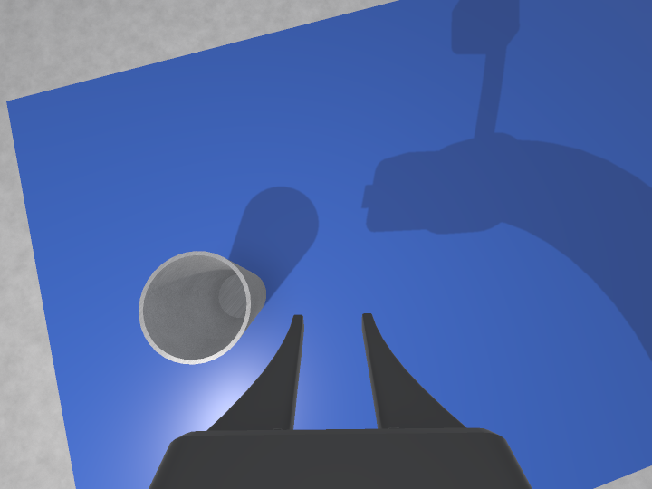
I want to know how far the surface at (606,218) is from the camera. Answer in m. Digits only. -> 0.303
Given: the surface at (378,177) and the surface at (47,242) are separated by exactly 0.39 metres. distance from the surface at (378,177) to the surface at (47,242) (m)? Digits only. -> 0.39
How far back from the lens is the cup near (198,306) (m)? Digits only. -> 0.242
